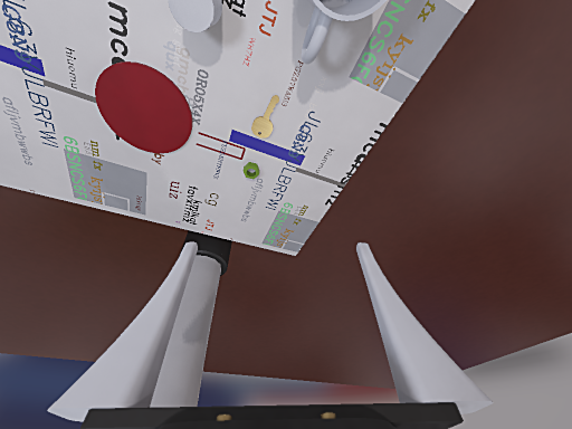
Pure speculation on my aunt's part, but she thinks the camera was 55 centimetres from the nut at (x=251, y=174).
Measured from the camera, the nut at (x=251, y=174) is 33.8 centimetres away.
